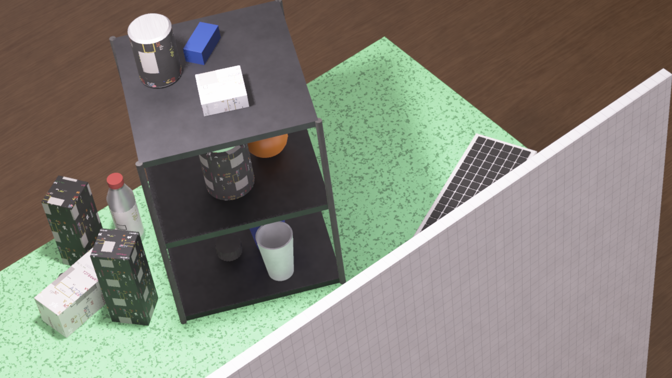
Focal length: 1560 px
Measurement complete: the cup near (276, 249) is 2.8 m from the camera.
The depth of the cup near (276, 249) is 2.8 m.
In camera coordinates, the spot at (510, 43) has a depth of 4.62 m.
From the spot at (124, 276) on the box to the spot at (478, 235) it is 0.67 m.
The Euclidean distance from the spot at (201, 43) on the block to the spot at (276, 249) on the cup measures 0.4 m.
